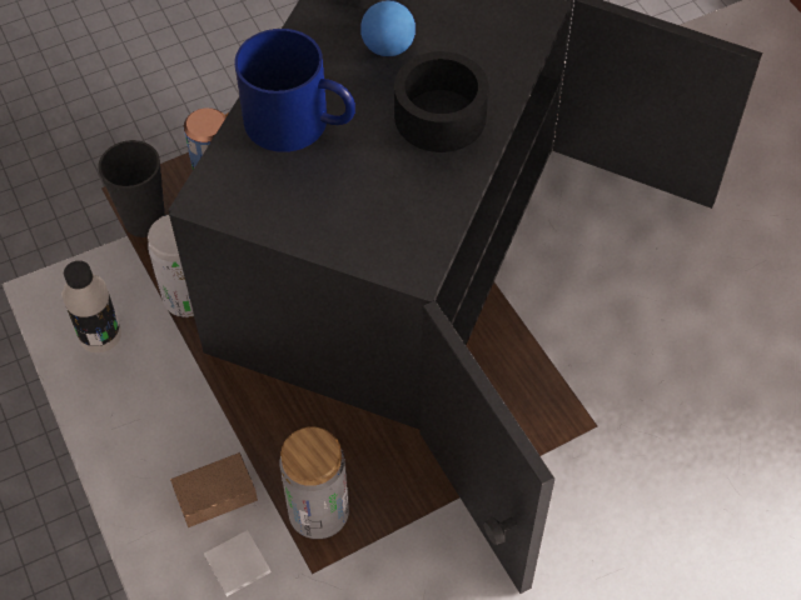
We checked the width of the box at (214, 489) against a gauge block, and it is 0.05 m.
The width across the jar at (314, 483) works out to 0.06 m.
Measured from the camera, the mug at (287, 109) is 1.22 m away.
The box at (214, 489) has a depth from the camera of 1.32 m.
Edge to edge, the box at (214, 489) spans 0.05 m.
